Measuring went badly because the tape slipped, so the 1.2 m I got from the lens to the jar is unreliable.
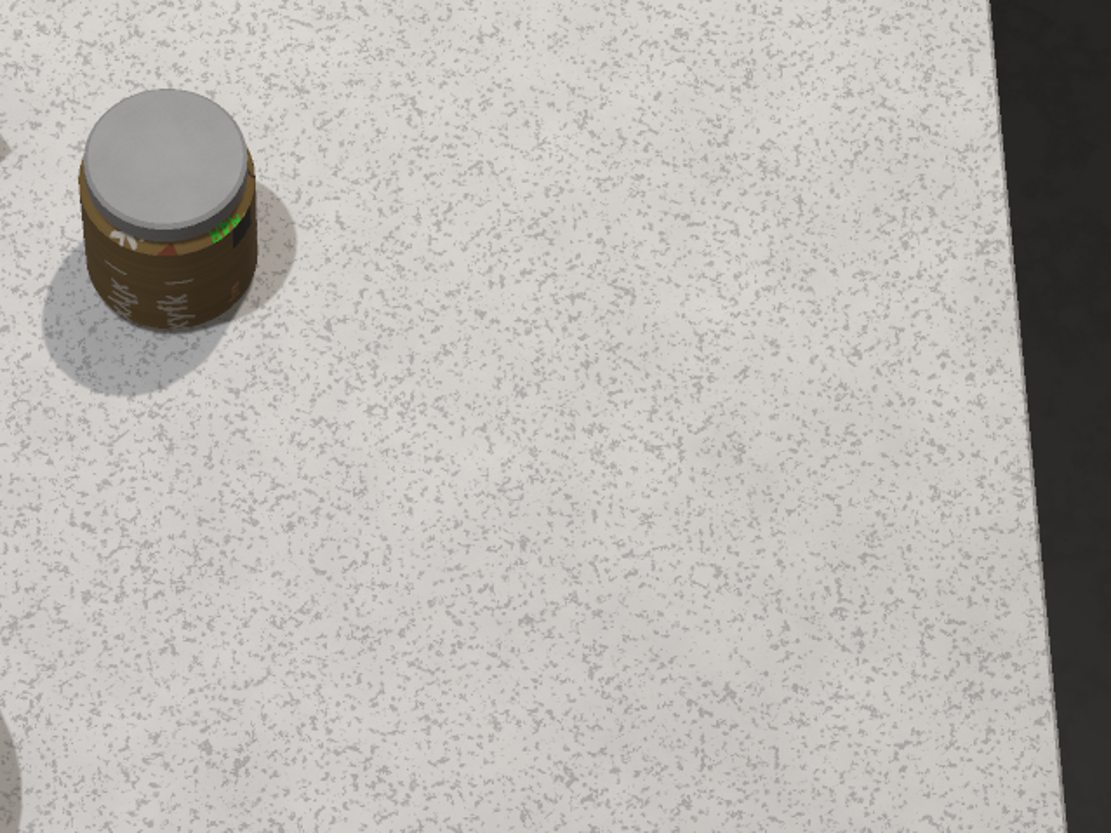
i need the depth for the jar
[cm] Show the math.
Actual size ≈ 11.4 cm
Opposite edges: (162, 89), (173, 327)
Size in pixels = √((173 - 162)² + (327 - 89)²) = 238 px
Focal length ≈ 4680 px
Distance = focal length × actual size / size in pixels = 4680 × 11.4 / 238 = 224.2 cm
